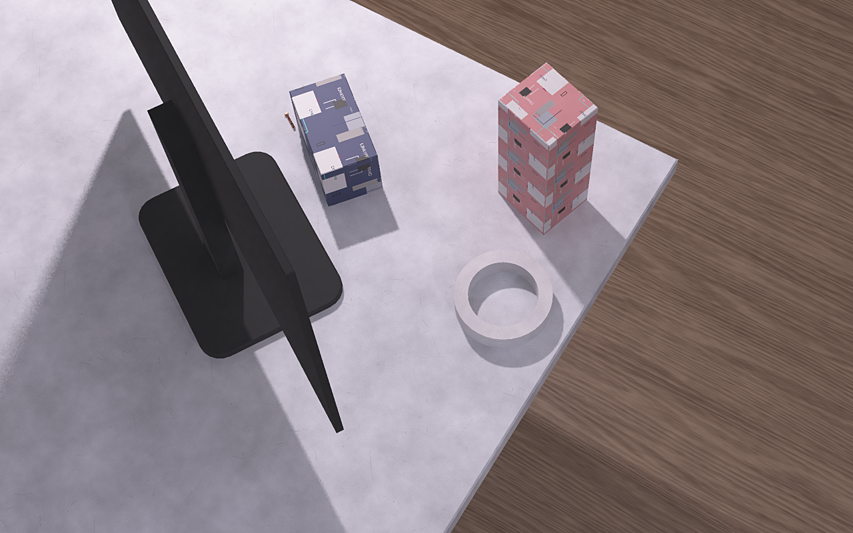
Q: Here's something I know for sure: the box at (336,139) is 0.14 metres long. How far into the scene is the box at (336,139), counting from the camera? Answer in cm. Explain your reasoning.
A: True size ≈ 14.0 cm (your figure)
Opposite edges: (315, 82), (358, 196)
Apparent size = √((358 - 315)² + (196 - 82)²) = 122 px
Focal length ≈ 1340 px
Depth = focal length · true size / apparent size = 1340 · 14.0 / 122 = 153.8 cm
